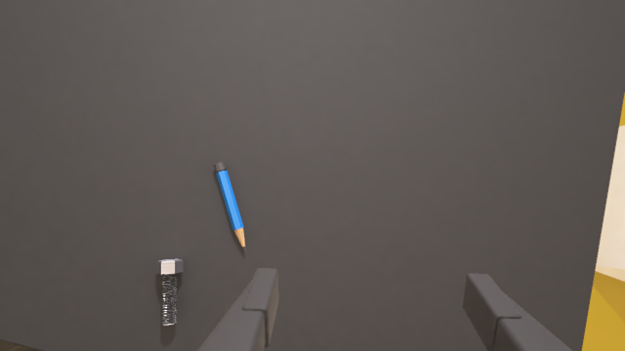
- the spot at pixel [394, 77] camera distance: 39.5 cm
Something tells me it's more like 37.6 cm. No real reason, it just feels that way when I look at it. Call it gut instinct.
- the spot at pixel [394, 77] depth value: 39.5 cm
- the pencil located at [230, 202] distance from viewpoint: 33.6 cm
